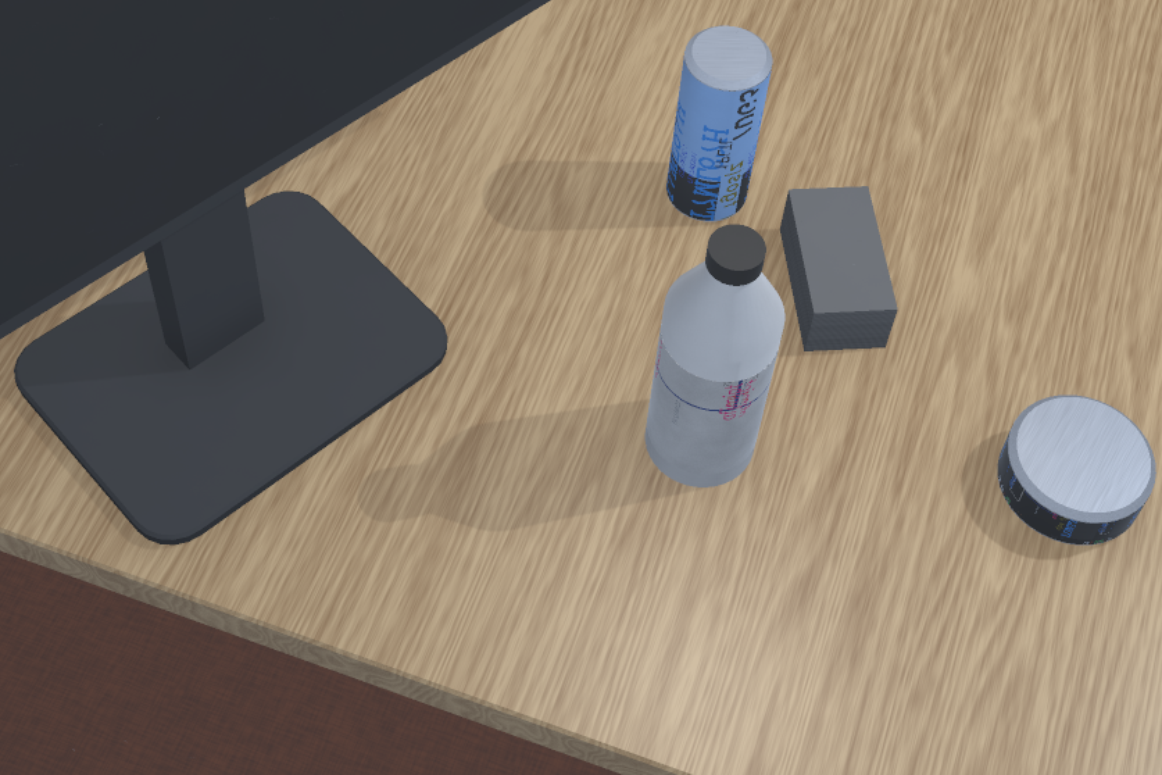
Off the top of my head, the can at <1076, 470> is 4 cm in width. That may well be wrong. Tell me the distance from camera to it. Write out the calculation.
Real span ~ 8.3 cm
Edge pixels: (1006, 438), (1145, 501)
Span in the image = sqrt((1145 - 1006)**2 + (501 - 438)**2) = 153 px
Focal length ~ 1800 px
Distance from the camera = focal length * real span / span in the image = 1800 * 8.3 / 153 = 97.6 cm
